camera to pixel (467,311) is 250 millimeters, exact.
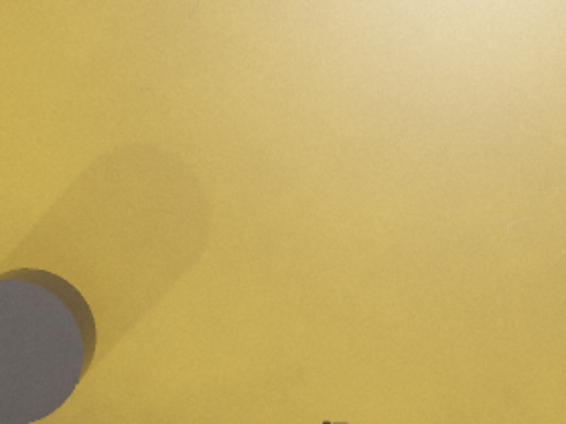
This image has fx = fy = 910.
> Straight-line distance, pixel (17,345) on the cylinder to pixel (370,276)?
94 millimeters
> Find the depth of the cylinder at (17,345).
229 millimeters
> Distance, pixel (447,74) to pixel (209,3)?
66 millimeters
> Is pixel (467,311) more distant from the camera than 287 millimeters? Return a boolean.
False
